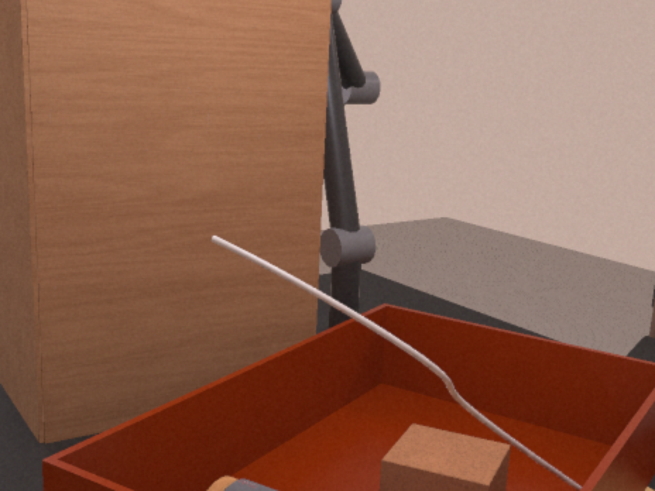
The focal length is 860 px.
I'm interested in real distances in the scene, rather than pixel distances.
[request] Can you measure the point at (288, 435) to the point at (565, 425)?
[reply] About 357mm.
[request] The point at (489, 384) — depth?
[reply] The camera is 1145mm from the point at (489, 384).
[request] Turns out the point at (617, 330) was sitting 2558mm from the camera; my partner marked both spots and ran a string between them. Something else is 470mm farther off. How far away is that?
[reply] That comes to 3028mm.
